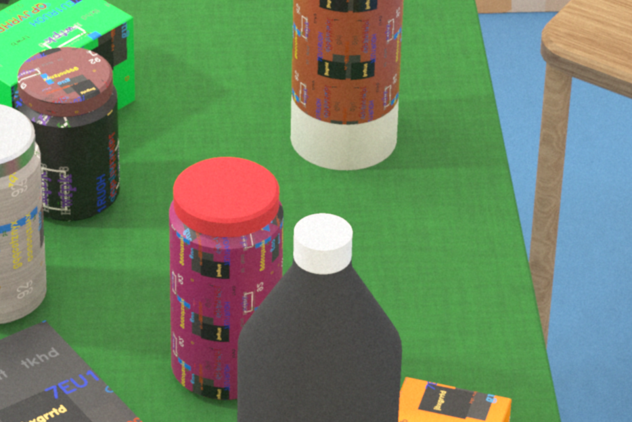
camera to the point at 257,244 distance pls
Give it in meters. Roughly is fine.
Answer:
1.8m
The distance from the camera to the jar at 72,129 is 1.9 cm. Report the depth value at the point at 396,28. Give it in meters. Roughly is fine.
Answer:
2m
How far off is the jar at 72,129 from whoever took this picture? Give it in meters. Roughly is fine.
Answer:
It looks closer to 1.9m, so I'd double-check that 1.9 cm.
